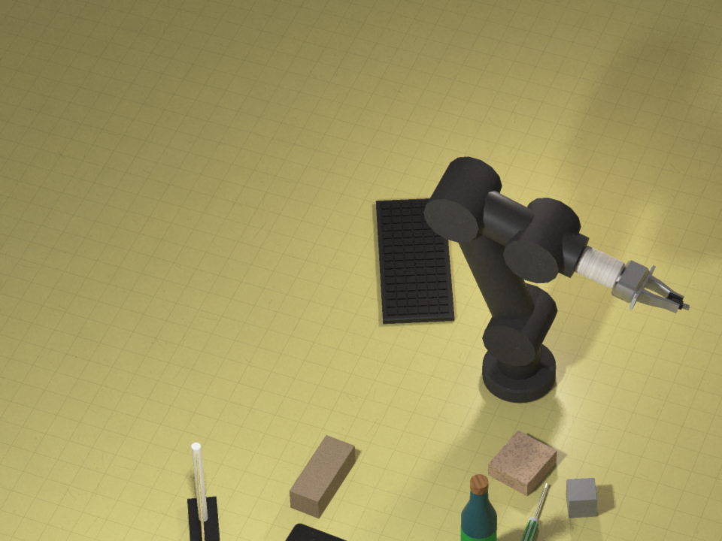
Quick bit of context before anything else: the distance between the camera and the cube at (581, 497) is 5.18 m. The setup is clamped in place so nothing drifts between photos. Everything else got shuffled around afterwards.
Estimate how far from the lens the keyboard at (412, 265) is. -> 5.59 m
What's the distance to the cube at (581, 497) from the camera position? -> 5.18 m
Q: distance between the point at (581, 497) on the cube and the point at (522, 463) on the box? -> 0.13 m
